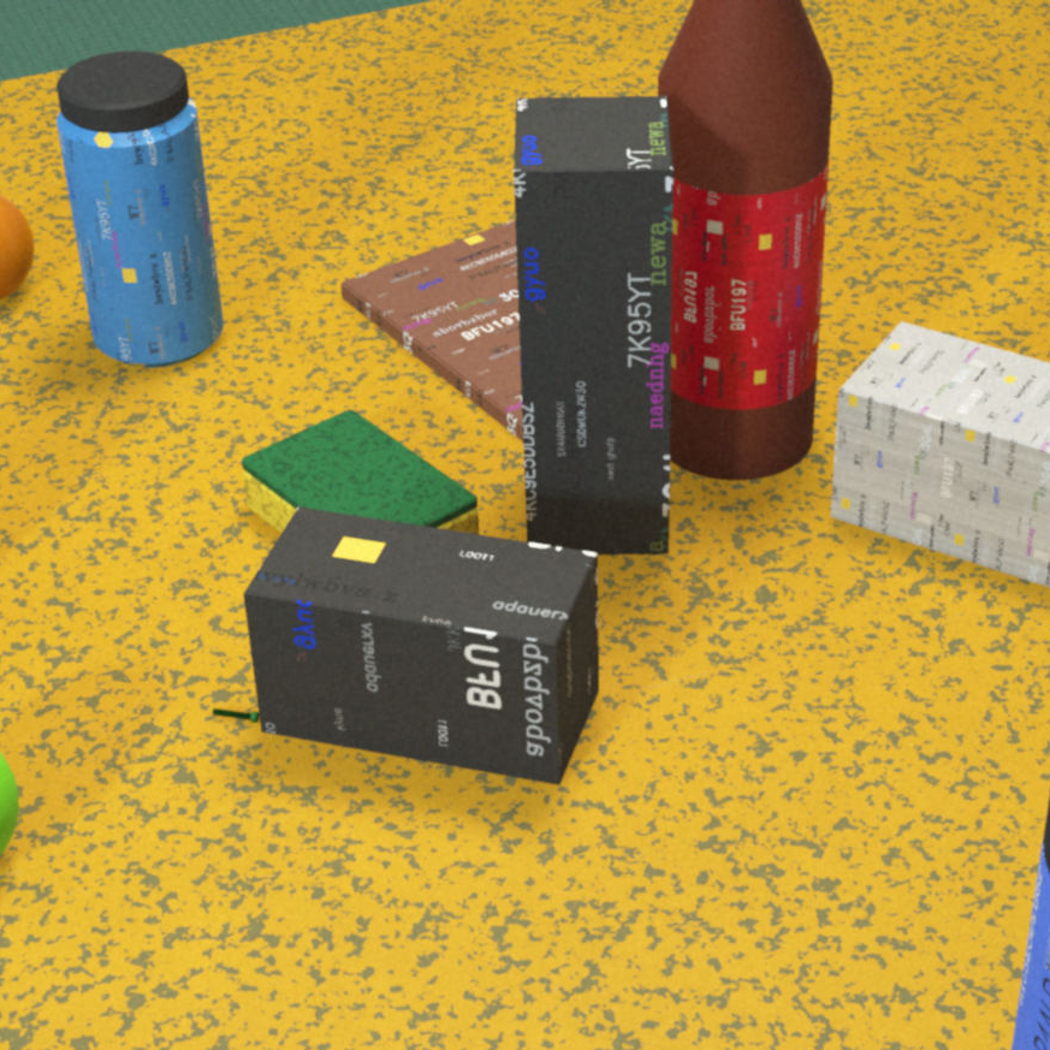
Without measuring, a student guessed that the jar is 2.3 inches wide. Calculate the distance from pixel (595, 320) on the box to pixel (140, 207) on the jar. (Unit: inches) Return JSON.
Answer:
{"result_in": 10.7}
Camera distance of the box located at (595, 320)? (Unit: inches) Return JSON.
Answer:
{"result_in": 38.4}
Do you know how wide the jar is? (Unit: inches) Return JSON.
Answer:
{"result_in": 2.6}
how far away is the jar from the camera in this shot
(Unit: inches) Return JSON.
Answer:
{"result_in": 44}
